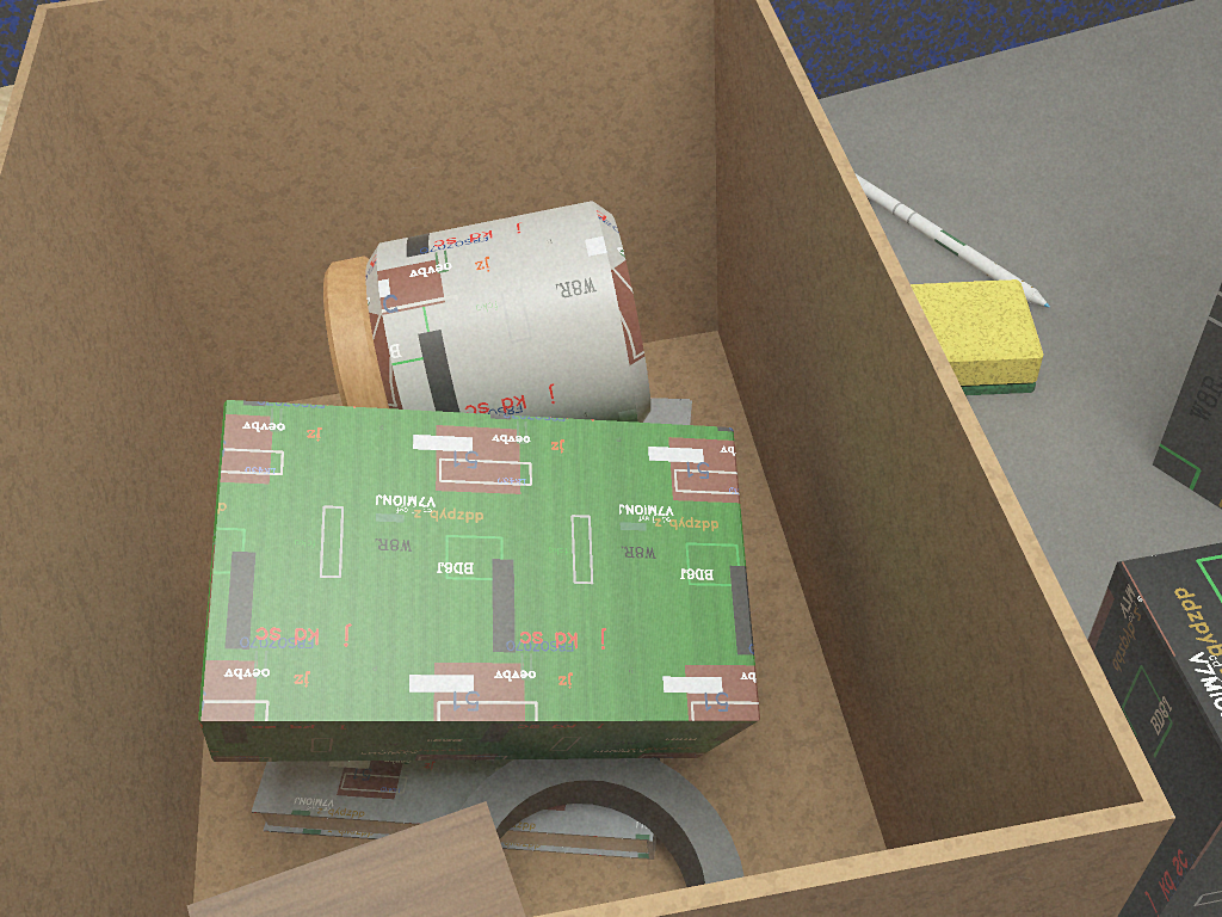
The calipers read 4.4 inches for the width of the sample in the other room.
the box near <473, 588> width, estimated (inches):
4.4
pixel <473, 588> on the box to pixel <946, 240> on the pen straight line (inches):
15.6
